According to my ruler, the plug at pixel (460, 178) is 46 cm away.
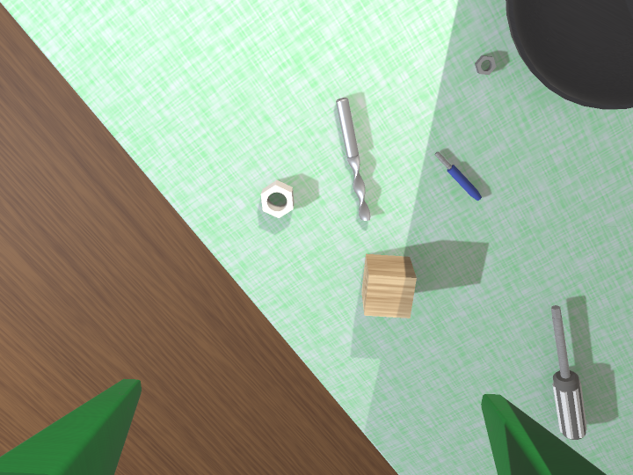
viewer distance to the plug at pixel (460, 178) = 46 cm
